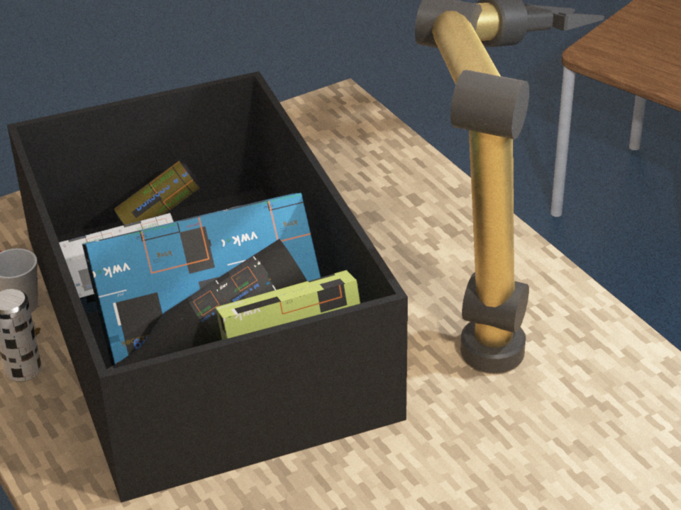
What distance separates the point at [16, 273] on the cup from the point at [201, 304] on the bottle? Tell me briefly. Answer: Estimated: 0.38 metres.
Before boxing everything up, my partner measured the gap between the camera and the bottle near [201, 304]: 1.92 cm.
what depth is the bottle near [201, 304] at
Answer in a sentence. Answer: 1.92 cm can't be right. It looks like about 1.92 metres.
